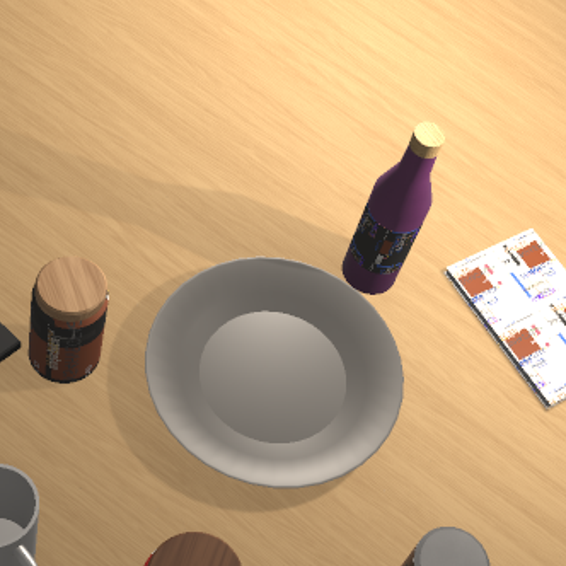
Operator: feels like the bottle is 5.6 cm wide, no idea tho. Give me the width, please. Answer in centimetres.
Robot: ~5.7 cm
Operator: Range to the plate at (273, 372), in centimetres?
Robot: ~119.2 cm
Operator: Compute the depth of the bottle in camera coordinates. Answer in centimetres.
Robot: ~117.3 cm
